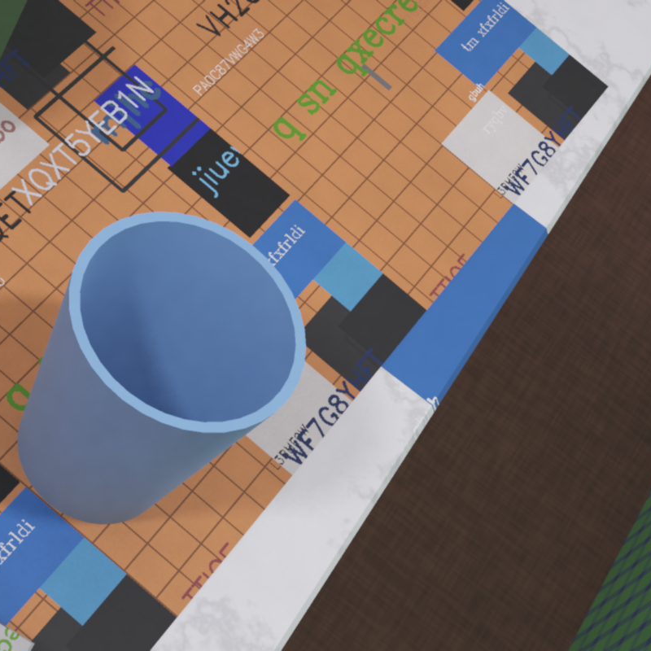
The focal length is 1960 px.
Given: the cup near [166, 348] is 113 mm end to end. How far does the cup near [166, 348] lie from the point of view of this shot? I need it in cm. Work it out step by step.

True size ≈ 11.3 cm, as given
Endpoints: (117, 522), (220, 225)
Apparent size = sqrt((220 - 117)^2 + (522 - 225)^2) = 314 px
Depth = focal length * true size / apparent size = 1960 * 11.3 / 314 = 70.5 cm
